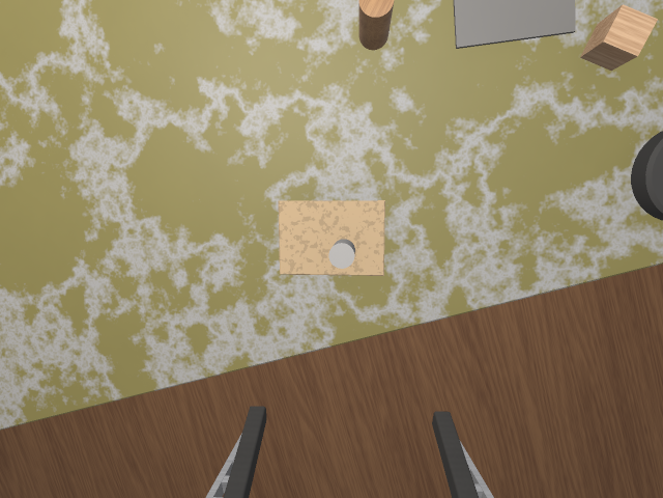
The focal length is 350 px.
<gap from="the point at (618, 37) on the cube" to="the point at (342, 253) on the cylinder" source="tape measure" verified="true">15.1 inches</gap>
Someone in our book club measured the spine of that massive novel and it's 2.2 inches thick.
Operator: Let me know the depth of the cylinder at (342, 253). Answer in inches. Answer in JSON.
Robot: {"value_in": 12.2}
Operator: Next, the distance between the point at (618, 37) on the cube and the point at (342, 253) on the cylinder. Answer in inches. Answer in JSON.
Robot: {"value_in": 15.1}
